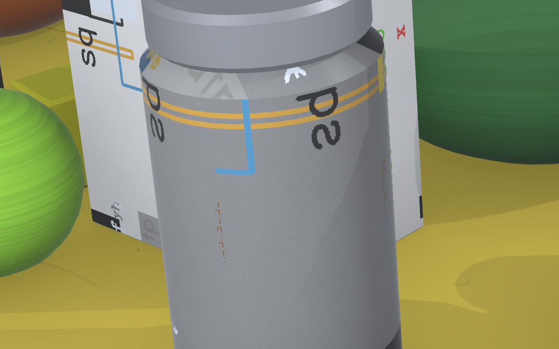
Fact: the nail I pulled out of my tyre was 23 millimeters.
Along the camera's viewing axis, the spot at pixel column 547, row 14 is 686 millimeters out.
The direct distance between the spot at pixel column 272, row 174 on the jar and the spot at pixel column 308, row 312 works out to 40 millimeters.
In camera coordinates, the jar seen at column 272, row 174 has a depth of 422 millimeters.
